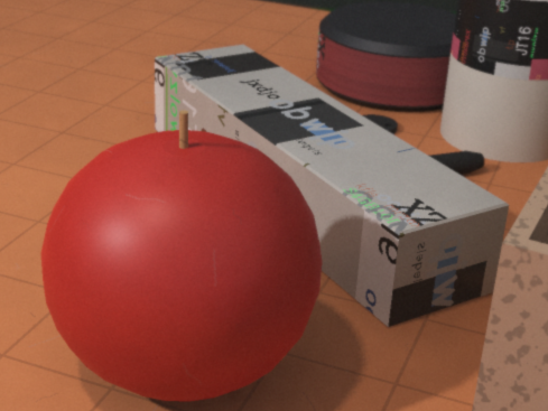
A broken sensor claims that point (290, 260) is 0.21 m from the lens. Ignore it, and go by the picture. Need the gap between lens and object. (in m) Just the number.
0.256
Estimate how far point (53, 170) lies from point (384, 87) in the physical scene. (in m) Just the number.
0.17
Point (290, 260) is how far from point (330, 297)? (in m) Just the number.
0.084
